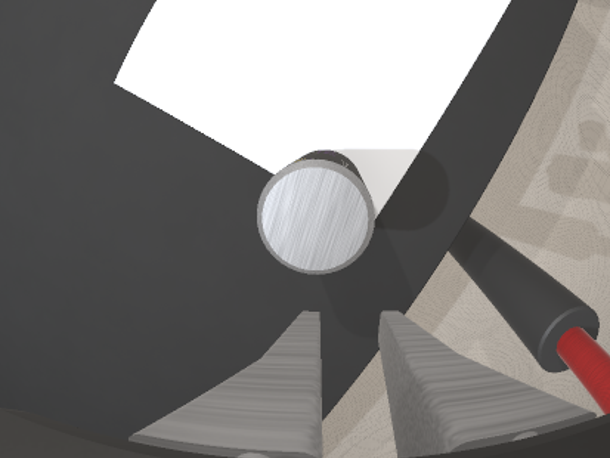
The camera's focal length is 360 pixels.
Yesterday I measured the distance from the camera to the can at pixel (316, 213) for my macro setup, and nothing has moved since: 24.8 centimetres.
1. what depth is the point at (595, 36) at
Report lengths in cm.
117.7 centimetres.
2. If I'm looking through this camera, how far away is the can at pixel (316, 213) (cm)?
24.8 centimetres.
